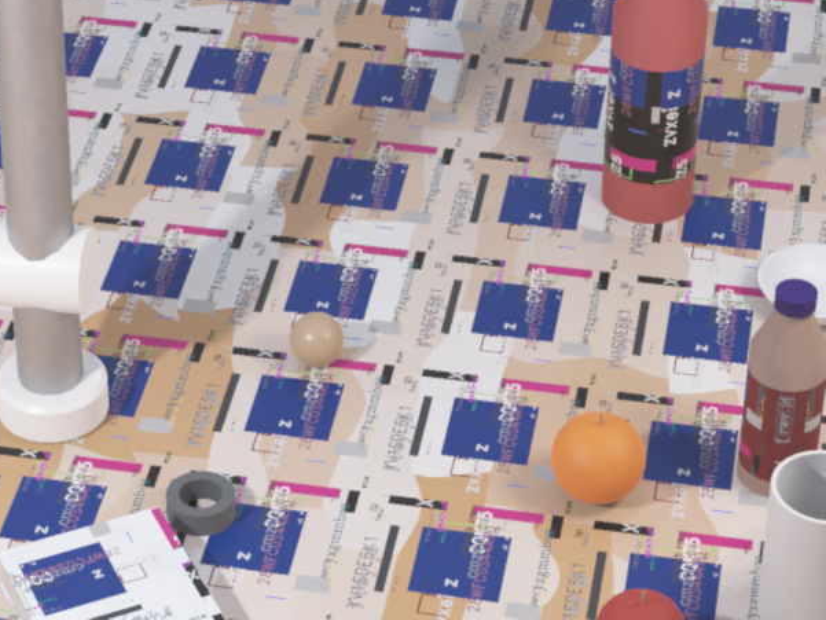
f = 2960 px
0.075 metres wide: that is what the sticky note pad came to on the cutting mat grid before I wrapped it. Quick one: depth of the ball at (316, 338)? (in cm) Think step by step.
True span ≈ 4.0 cm
Opposite edges: (290, 339), (342, 339)
Span in pixels = 342 - 290 = 52 px
Depth = focal length × true span / span in pixels = 2960 × 4.0 / 52 = 227.7 cm
